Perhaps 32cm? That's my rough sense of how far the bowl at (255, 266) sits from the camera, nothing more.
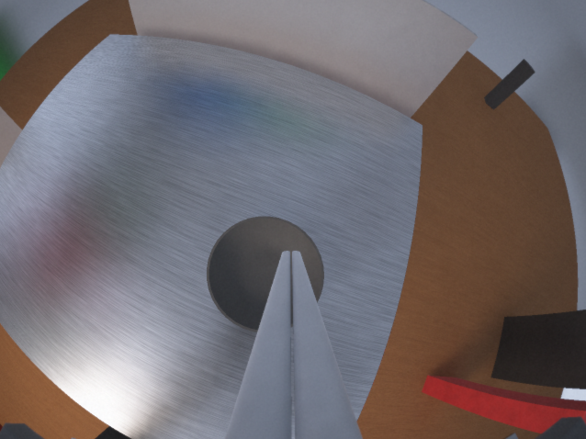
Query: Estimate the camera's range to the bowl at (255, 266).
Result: 30.2cm
